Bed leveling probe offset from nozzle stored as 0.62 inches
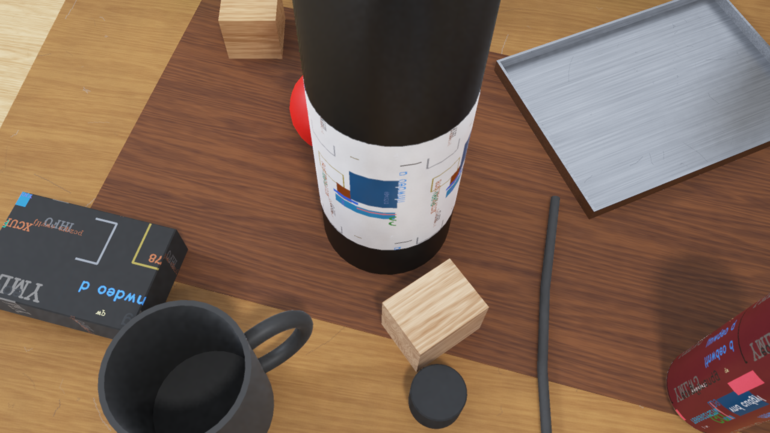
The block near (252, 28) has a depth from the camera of 19.8 inches.
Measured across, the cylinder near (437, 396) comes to 1.3 inches.
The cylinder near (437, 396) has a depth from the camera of 15.3 inches.
